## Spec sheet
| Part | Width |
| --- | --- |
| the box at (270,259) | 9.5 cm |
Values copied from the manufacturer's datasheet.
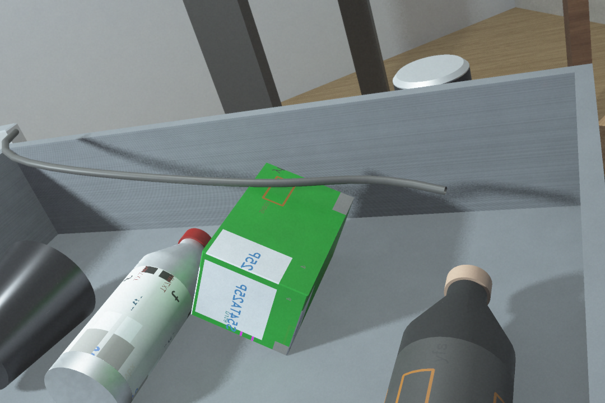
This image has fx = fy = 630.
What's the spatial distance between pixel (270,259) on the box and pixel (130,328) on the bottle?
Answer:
Roughly 13.6 cm
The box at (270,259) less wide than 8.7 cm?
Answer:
No
